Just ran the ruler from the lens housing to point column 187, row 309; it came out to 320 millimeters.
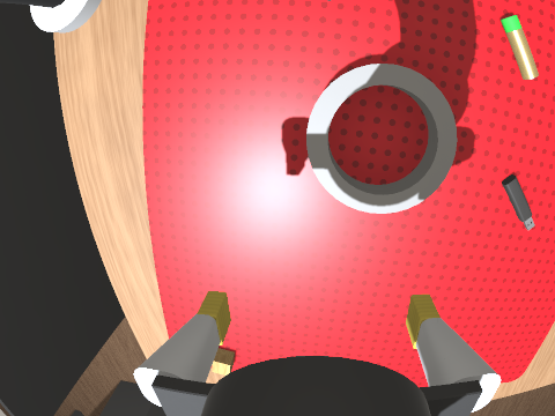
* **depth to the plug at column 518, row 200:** 217 millimeters
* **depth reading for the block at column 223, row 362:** 318 millimeters
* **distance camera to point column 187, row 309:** 320 millimeters
